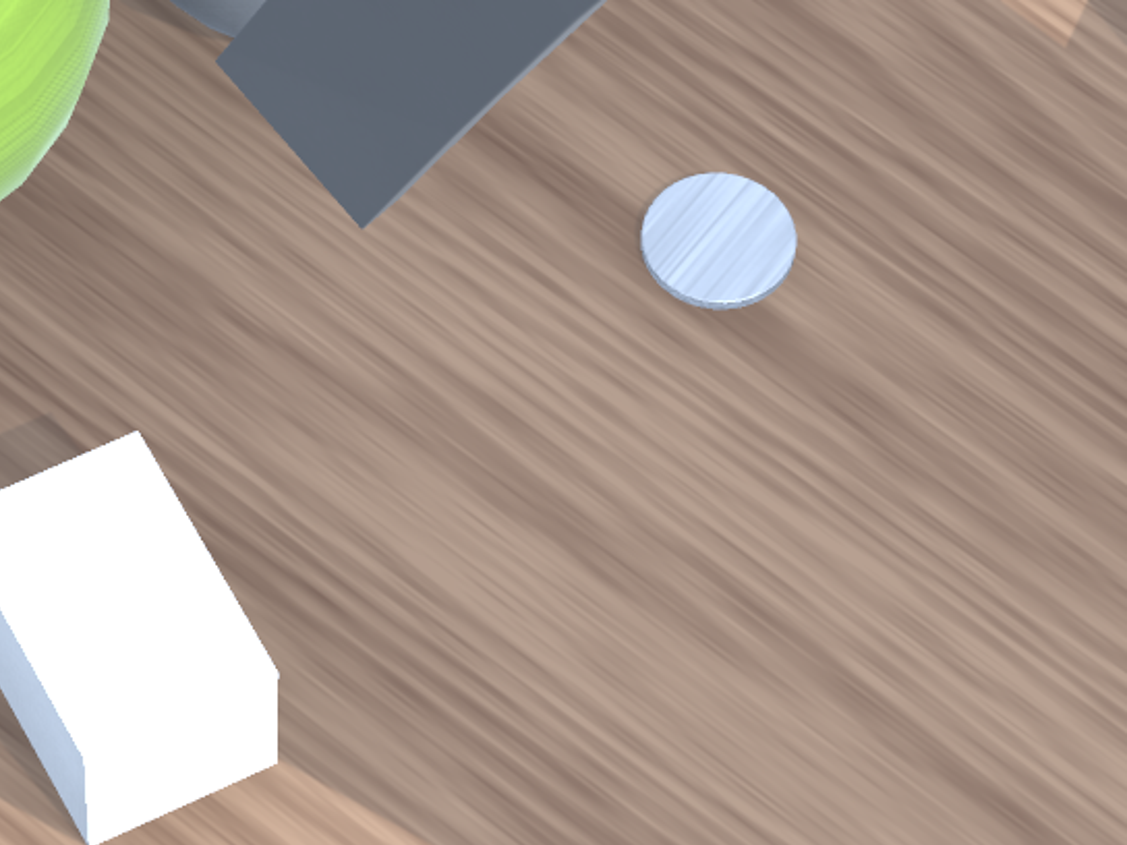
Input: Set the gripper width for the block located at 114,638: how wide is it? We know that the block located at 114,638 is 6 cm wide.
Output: 6 cm
